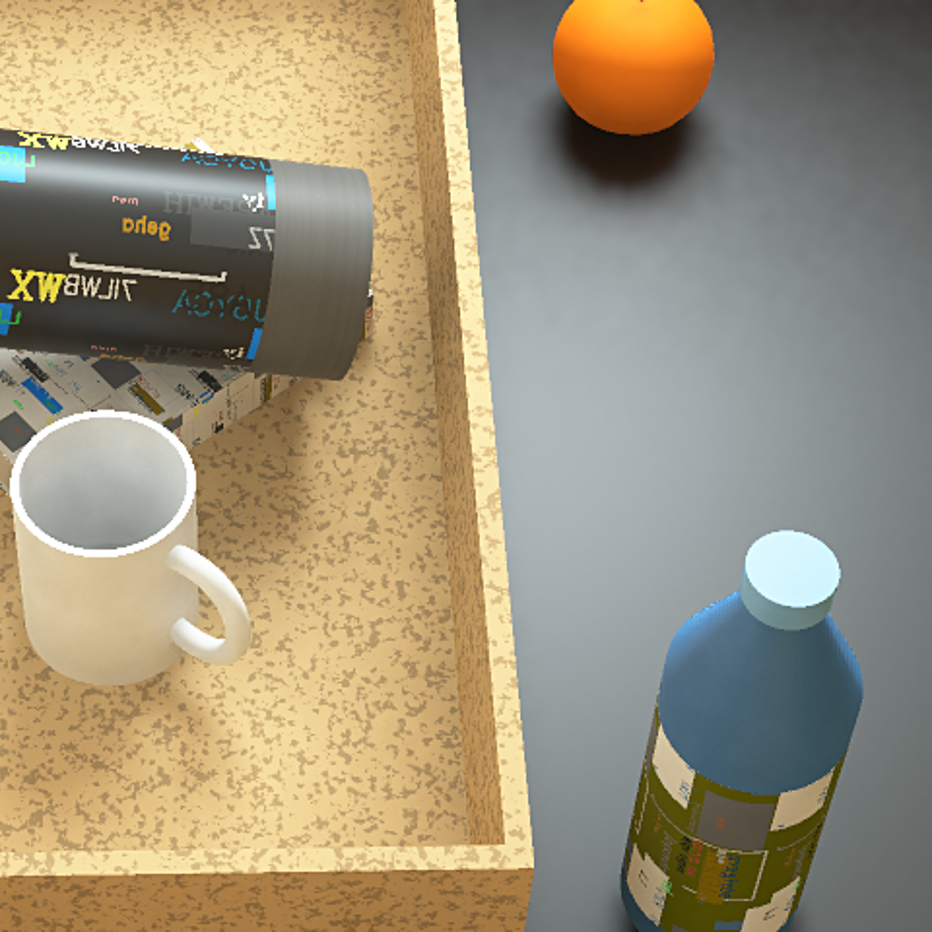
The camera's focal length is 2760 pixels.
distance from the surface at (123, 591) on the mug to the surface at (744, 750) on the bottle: 25.6 cm.
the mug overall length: 10.8 cm.
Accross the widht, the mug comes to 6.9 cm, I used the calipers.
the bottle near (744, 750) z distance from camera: 91.1 cm.
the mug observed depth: 104.8 cm.
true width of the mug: 6.9 cm.
